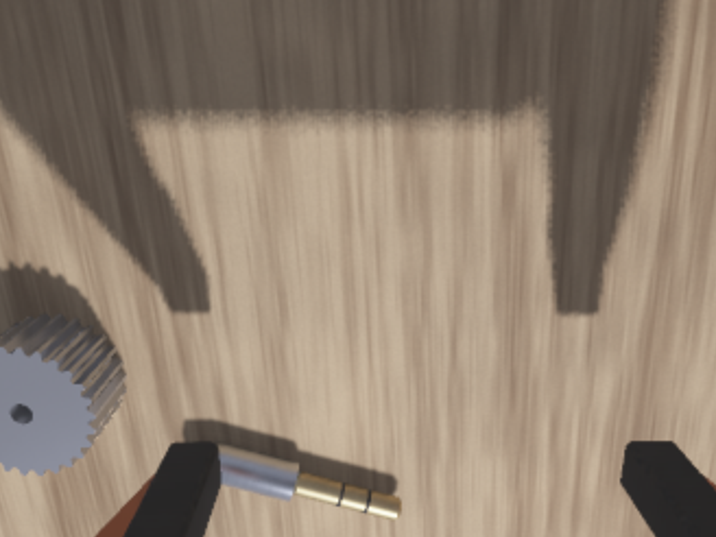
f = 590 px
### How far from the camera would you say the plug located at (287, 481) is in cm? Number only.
15.5

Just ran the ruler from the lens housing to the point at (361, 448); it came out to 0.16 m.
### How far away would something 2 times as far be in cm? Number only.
32

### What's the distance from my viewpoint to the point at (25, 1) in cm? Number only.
12.5

